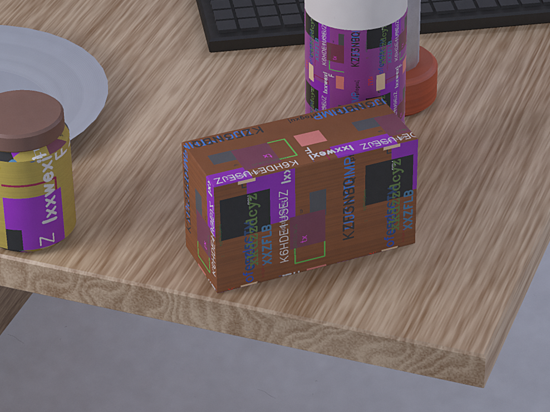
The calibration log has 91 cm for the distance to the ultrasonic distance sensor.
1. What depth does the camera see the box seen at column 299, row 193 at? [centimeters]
152 cm
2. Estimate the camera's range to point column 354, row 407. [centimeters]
246 cm
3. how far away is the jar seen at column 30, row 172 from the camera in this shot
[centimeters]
154 cm
